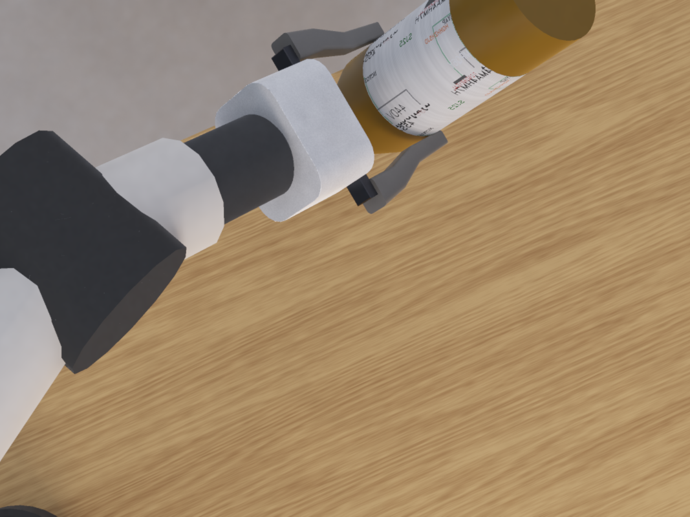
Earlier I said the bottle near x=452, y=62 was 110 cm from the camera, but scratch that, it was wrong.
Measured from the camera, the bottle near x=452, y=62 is 66.6 cm away.
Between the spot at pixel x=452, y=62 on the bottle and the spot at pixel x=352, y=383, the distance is 30.1 cm.
